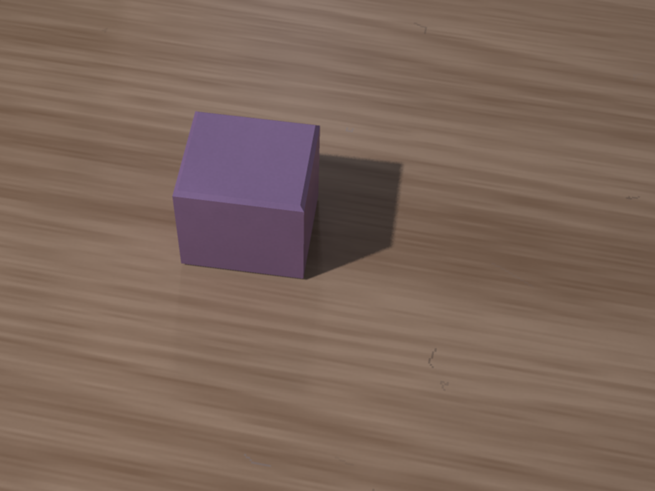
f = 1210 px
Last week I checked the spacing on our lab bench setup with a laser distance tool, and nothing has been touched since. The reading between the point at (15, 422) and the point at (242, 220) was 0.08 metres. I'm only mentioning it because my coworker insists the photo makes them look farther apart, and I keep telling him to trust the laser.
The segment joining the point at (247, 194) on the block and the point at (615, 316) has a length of 0.109 metres.
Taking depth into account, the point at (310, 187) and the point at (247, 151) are 0.02 metres apart.
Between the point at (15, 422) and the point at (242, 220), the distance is 0.08 metres.
